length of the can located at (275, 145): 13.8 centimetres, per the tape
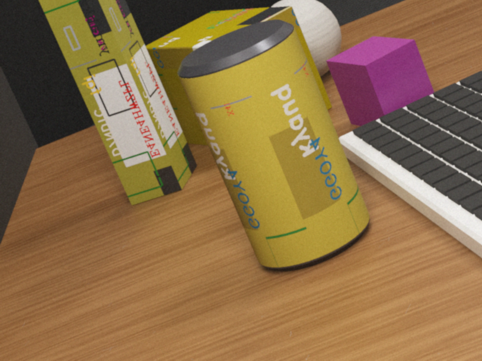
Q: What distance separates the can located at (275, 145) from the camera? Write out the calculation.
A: Real size ≈ 13.8 cm (as stated)
Edges: (228, 33), (325, 260)
Apparent size = √((325 - 228)² + (260 - 33)²) = 247 px
Focal length ≈ 1410 px
Distance from the camera = focal length · real size / apparent size = 1410 · 13.8 / 247 = 78.8 cm
